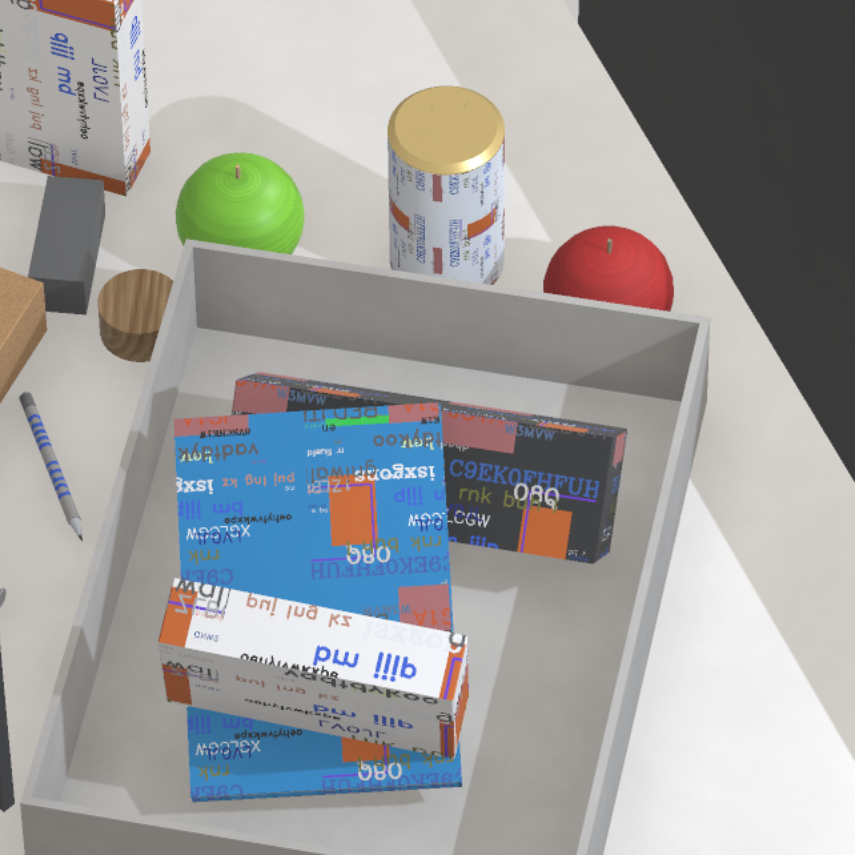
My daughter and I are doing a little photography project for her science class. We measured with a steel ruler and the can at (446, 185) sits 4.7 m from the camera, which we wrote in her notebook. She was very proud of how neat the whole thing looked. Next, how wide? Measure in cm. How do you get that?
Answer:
Distance from the camera = 470.0 cm (given)
Endpoints: (389, 185), (504, 185)
Size in pixels = 504 - 389 = 115 px
Focal length ≈ 6840 px
Physical size = distance from the camera * size in pixels / focal length = 470.0 * 115 / 6840 = 7.9 cm
